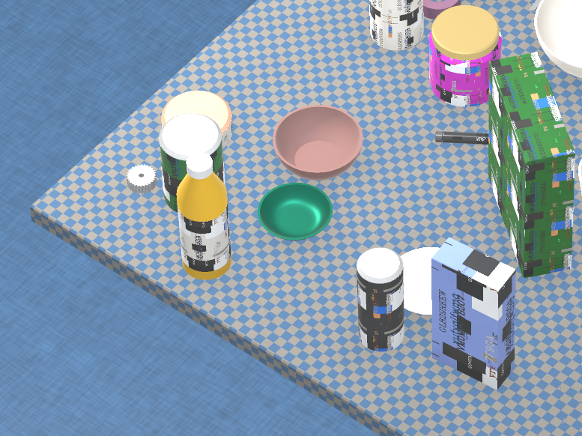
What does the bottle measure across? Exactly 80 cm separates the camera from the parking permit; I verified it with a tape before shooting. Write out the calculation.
Distance from the camera ≈ 461.5 cm
Edges: (178, 218), (228, 214)
Span in the image = √((228 - 178)² + (218 - 214)²) = 50 px
Focal length ≈ 3980 px
Real span = distance from the camera · span in the image / focal length = 461.5 · 50 / 3980 = 5.8 cm
